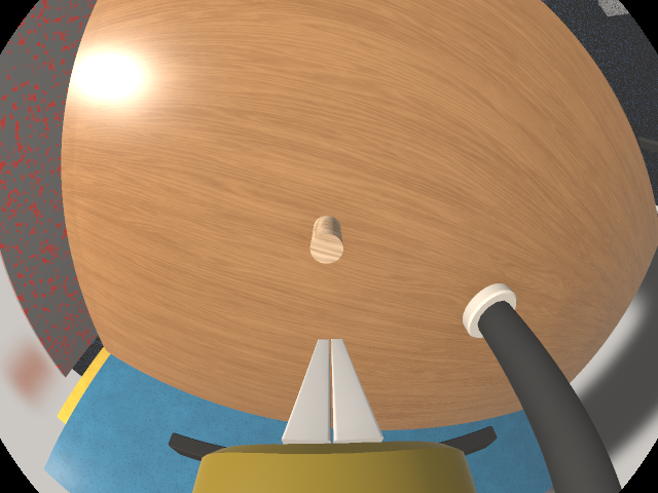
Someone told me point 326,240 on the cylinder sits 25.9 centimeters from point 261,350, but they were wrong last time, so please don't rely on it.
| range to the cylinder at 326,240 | 19.1 centimeters |
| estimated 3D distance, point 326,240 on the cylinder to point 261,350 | 22.6 centimeters |
